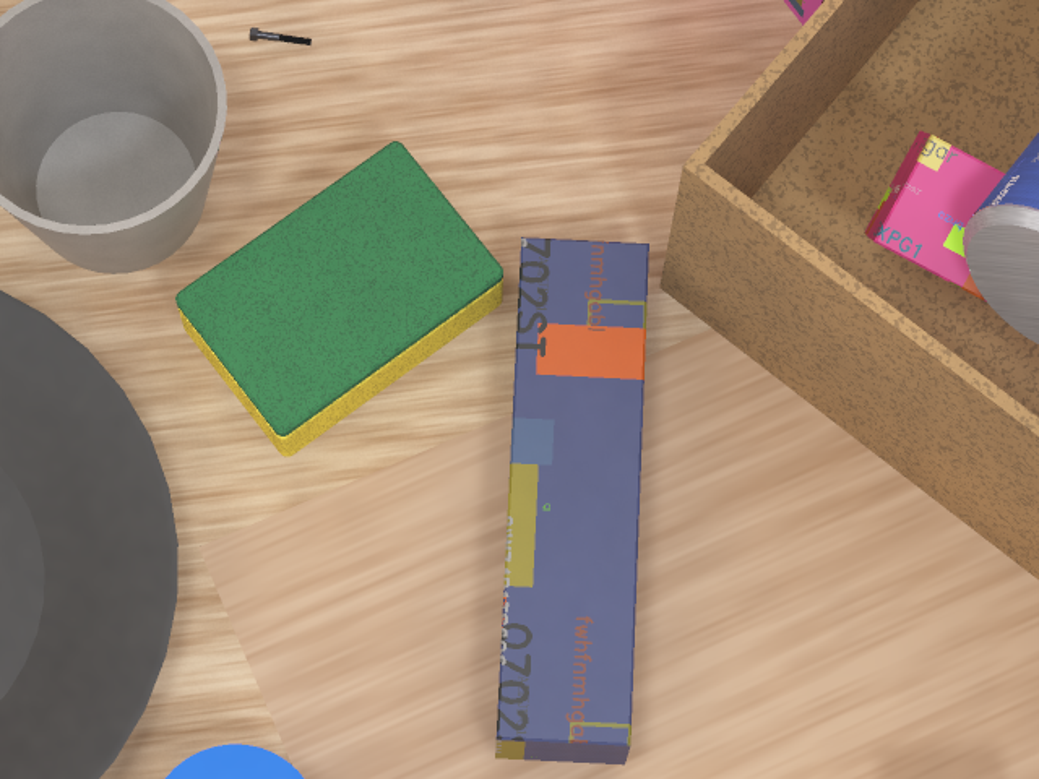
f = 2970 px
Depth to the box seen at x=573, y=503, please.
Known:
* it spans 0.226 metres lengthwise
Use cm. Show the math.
Real span = 22.6 cm (given)
Endpoints: (562, 760), (588, 241)
Apparent span = sqrt((588 - 562)^2 + (760 - 241)^2) = 520 px
Depth = focal length * real span / apparent span = 2970 * 22.6 / 520 = 129.1 cm
